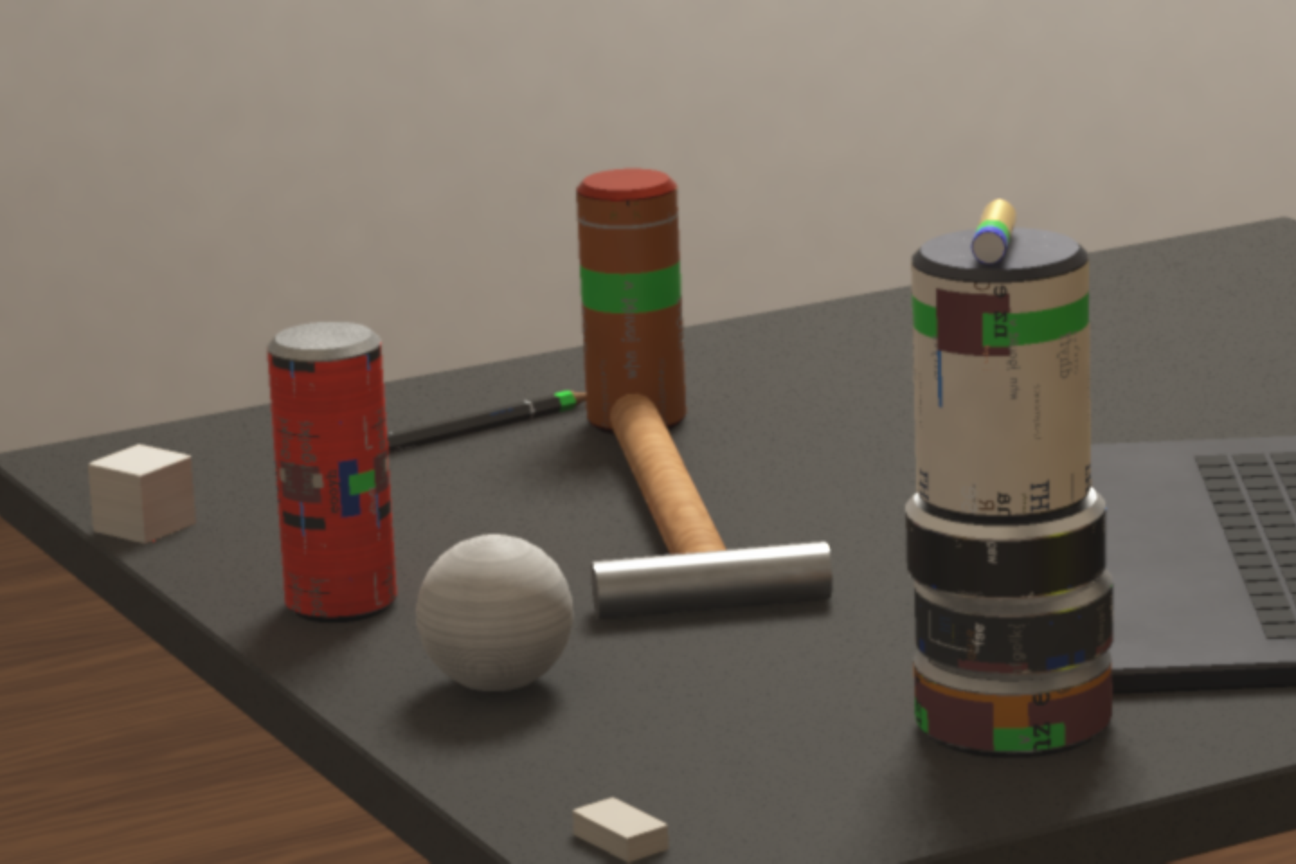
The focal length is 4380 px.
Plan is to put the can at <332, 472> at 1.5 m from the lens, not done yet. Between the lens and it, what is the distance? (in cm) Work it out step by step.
Actual span ≈ 14.1 cm
Opposite edges: (322, 322), (342, 622)
Span in the image = √((342 − 322)² + (622 − 322)²) = 301 px
Depth = focal length × actual span / span in the image = 4380 × 14.1 / 301 = 205.2 cm
